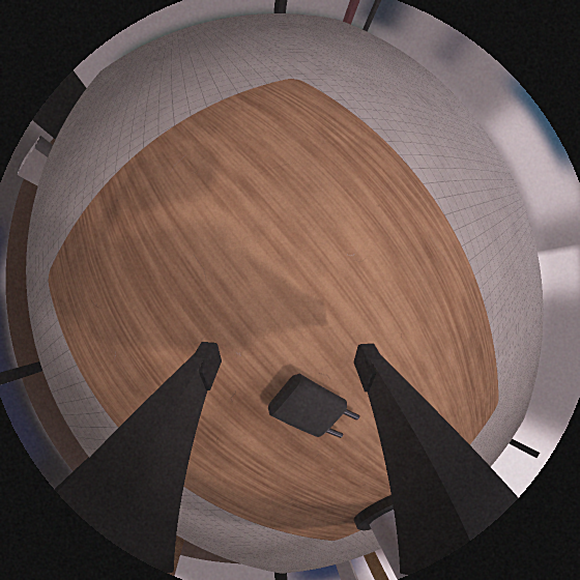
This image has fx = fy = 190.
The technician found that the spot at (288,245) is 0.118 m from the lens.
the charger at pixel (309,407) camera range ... 0.102 m
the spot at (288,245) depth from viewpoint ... 0.118 m
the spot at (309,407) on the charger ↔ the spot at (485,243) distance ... 0.268 m
